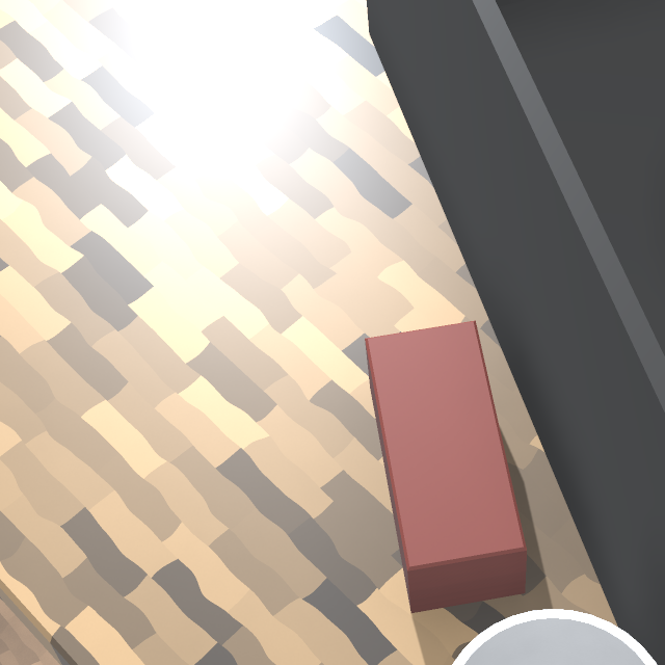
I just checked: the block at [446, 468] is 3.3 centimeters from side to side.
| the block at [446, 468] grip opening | 3.3 centimeters |
